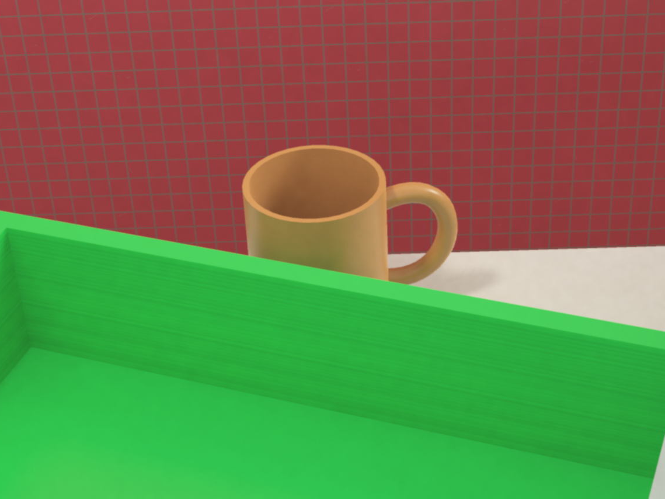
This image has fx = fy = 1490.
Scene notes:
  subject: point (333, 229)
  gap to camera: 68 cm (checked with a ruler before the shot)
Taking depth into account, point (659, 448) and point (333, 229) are 17 cm apart.
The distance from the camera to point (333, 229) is 68 cm.
